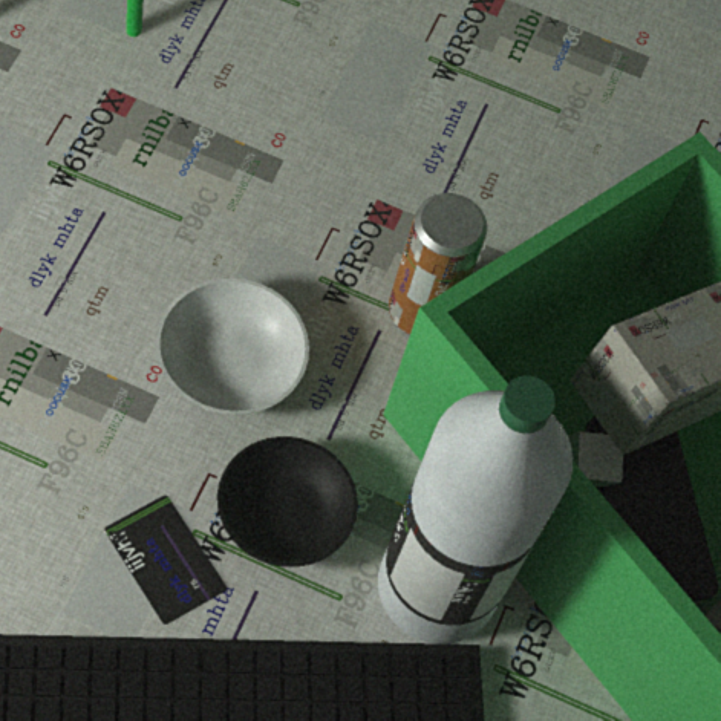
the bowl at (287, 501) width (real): 10.1 cm
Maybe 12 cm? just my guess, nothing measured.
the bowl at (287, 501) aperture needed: 10.1 cm
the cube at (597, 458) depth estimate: 134.6 cm
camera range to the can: 136.4 cm
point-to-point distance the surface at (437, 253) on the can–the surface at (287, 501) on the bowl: 21.2 cm
